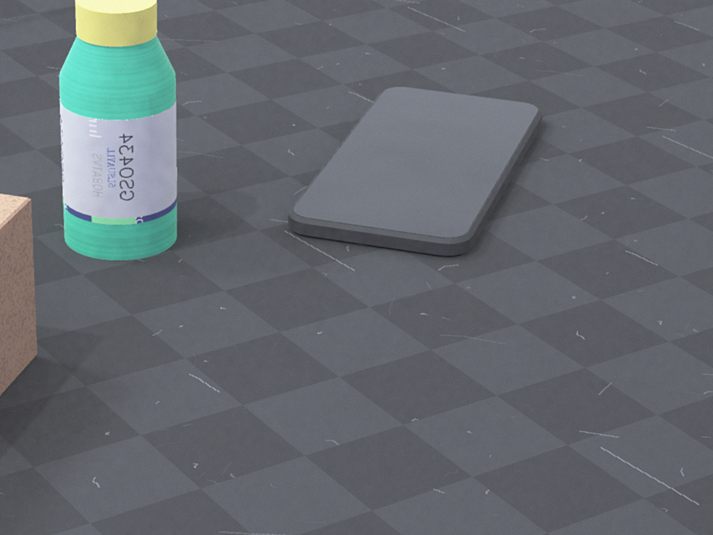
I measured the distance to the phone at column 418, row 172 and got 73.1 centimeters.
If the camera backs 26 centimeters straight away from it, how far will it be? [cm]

That would be 99.1 centimeters.

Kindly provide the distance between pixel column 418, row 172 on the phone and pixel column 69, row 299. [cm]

A string stretched from pixel column 418, row 172 on the phone to pixel column 69, row 299 would measure 13.6 centimeters.

